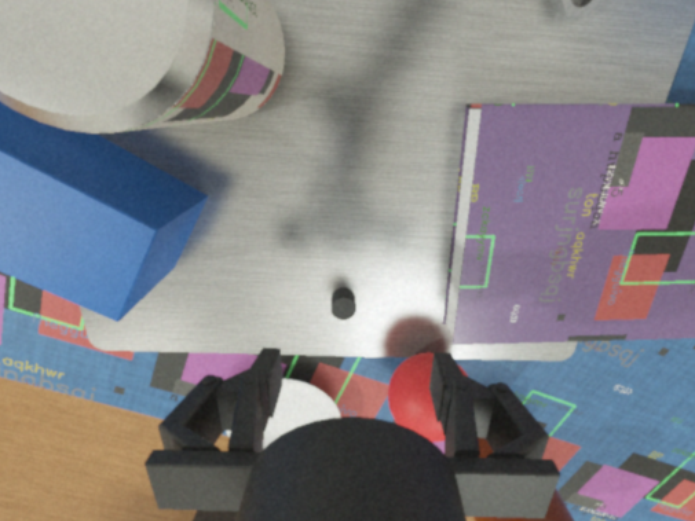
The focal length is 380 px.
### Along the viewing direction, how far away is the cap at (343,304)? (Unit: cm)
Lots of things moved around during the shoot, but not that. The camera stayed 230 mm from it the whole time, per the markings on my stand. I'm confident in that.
23

